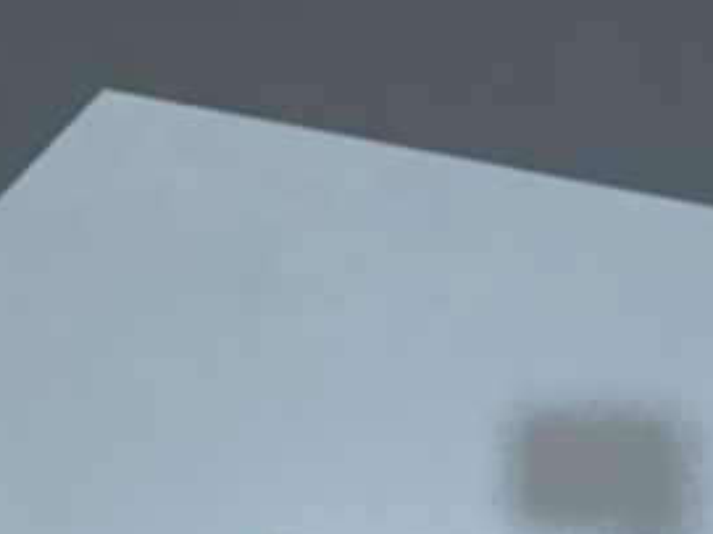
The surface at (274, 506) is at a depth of 11 in.
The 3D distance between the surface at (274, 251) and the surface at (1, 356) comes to 7 in.
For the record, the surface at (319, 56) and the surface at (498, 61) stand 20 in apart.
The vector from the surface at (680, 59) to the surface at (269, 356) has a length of 64 in.
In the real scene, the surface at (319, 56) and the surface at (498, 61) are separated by 20 in, point to point.
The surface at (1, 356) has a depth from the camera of 14 in.
